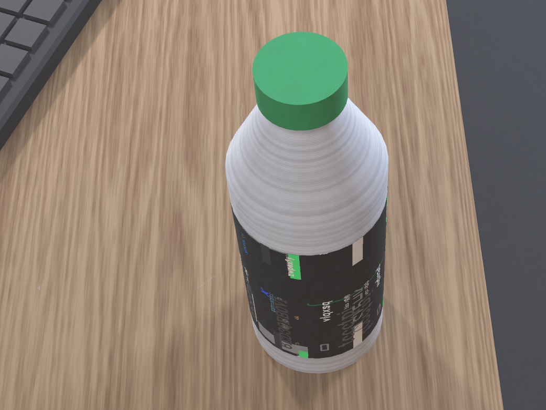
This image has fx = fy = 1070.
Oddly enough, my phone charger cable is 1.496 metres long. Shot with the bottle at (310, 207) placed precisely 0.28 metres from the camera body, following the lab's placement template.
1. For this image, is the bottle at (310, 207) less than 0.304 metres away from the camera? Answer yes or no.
Yes.
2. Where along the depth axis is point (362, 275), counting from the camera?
0.315 metres.
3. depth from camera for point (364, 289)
0.323 metres.
